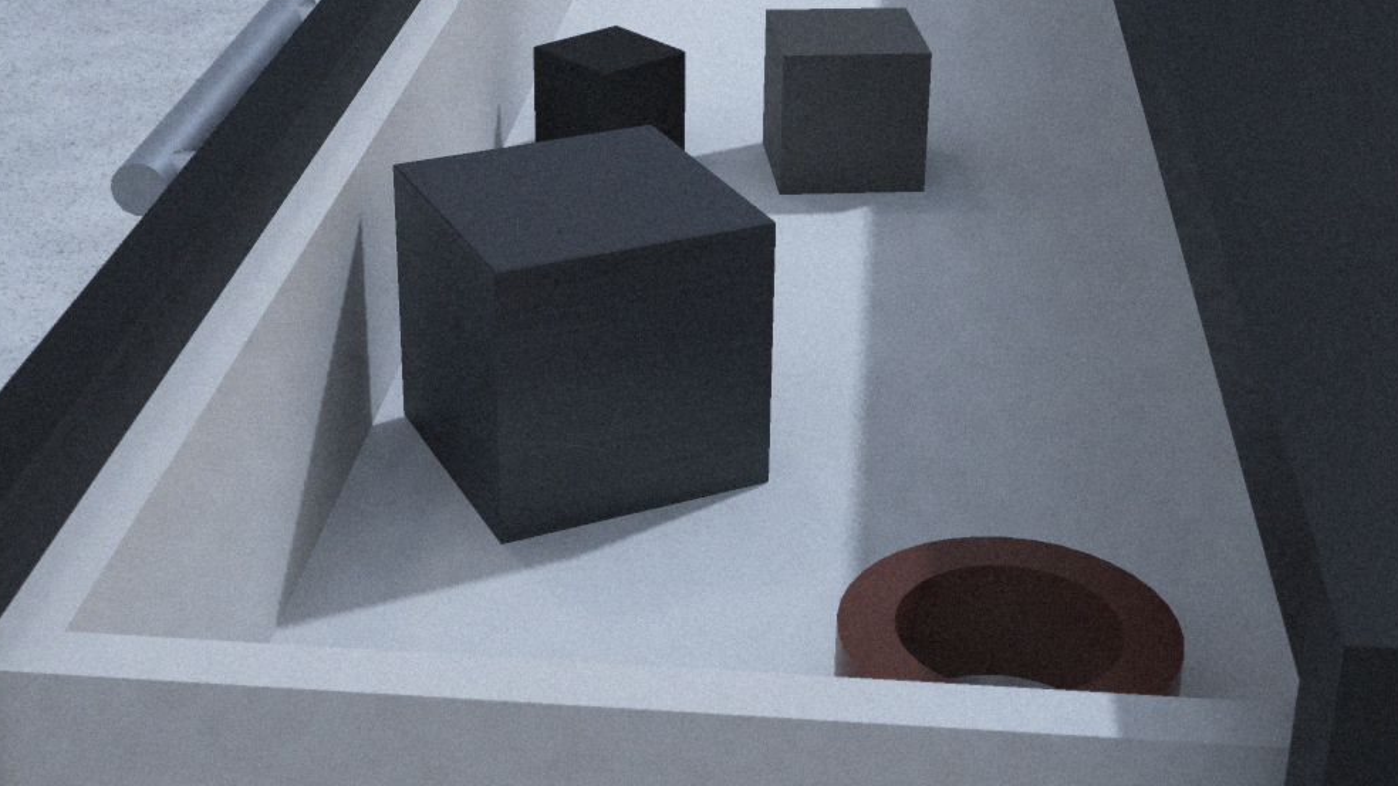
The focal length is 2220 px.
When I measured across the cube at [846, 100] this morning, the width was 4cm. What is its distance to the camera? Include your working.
True size ≈ 4.0 cm (as stated)
Edges: (763, 100), (928, 100)
Size in the image = 928 - 763 = 165 px
Distance from the camera = focal length · true size / size in the image = 2220 · 4.0 / 165 = 53.8 cm
